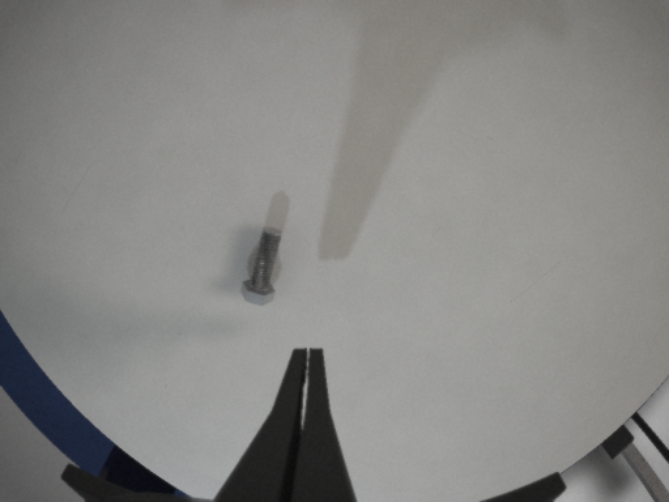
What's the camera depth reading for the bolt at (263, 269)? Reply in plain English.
Its depth is about 111 mm.
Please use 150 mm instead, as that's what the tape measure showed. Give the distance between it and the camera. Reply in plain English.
Depth: 150 mm.
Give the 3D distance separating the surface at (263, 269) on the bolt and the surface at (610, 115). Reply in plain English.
I get 274 mm.
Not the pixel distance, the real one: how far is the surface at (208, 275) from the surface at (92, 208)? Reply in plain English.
Straight line: 99 mm.
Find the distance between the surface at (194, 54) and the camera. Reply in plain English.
122 mm.
